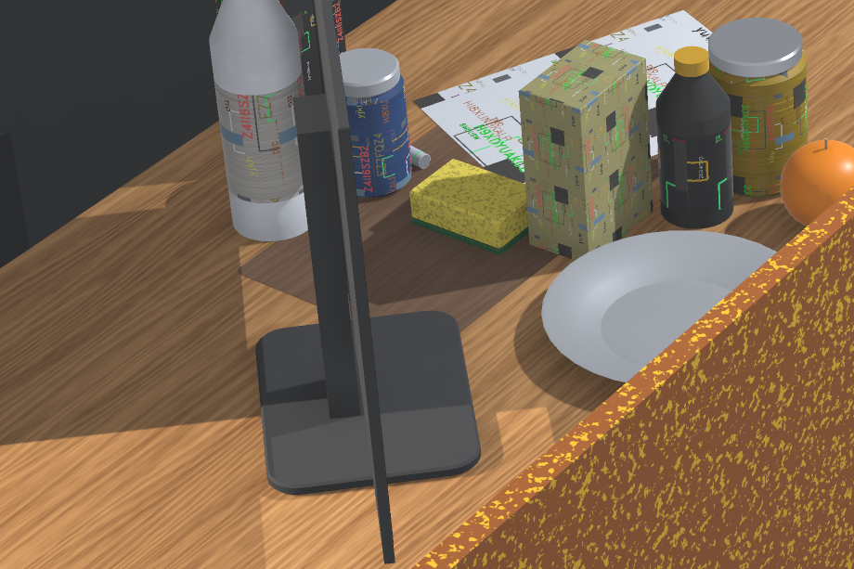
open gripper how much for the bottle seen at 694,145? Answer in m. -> 0.06 meters
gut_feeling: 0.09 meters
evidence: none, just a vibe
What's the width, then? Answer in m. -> 0.06 meters
